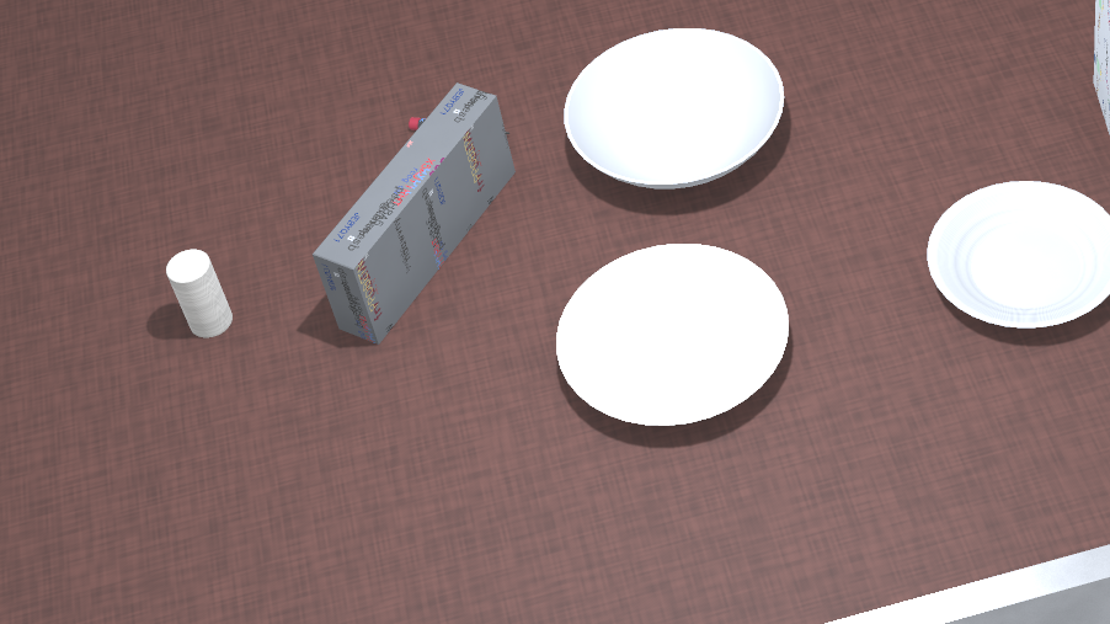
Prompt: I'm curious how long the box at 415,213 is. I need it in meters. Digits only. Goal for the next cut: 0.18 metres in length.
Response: 0.2

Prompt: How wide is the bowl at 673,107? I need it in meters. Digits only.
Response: 0.17

